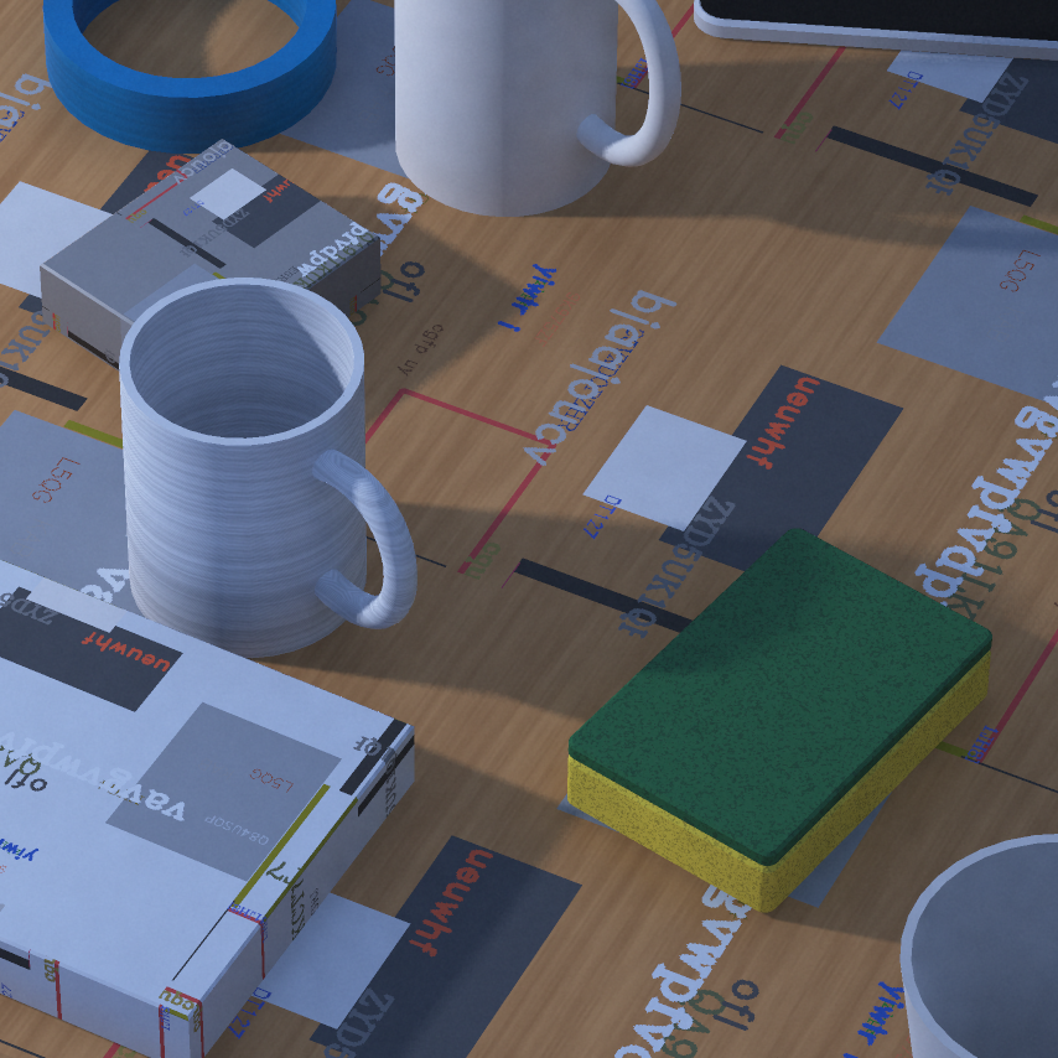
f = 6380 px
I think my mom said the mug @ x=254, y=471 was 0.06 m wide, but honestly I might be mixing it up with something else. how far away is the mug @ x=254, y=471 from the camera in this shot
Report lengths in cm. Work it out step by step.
True span ≈ 7.3 cm
Opposite edges: (126, 496), (365, 437)
Span in the image = sqrt((365 - 126)^2 + (496 - 437)^2) = 246 px
Depth = focal length * true span / span in the image = 6380 * 7.3 / 246 = 189.3 cm
